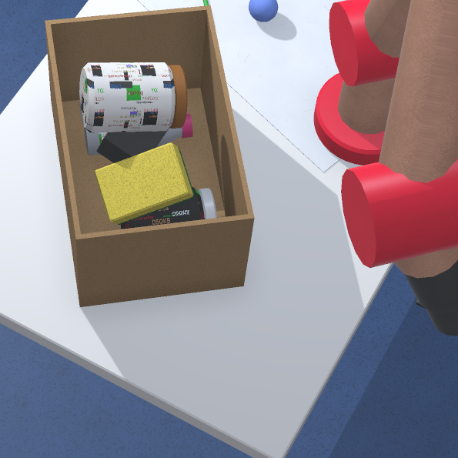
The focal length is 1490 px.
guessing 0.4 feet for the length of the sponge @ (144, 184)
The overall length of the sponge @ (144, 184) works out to 0.3 feet.
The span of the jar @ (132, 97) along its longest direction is 0.4 feet.
